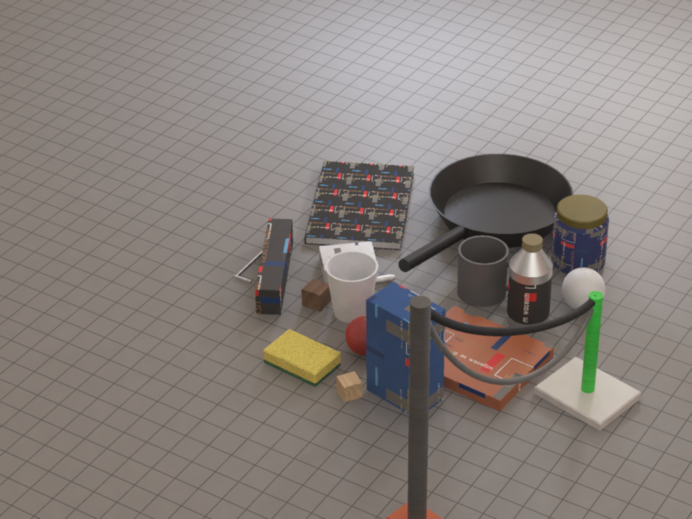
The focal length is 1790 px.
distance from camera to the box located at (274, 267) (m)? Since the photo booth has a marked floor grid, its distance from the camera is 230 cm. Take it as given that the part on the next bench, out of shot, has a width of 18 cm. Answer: 2.3 m.
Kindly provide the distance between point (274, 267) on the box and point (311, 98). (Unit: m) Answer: 0.49 m.
